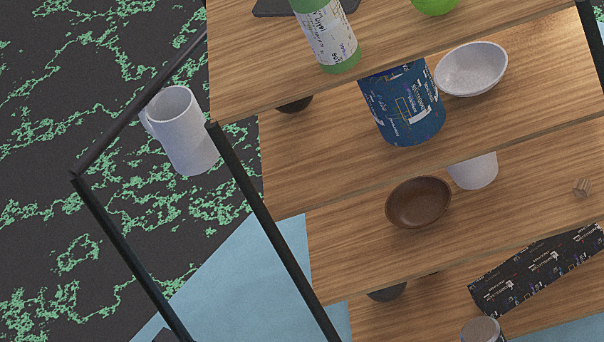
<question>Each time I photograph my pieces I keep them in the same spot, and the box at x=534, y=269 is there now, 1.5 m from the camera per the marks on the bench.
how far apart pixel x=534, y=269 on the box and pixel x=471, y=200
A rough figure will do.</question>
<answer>0.1 m</answer>
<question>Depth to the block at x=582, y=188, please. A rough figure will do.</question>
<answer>1.4 m</answer>
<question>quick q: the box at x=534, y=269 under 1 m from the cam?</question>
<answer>no</answer>
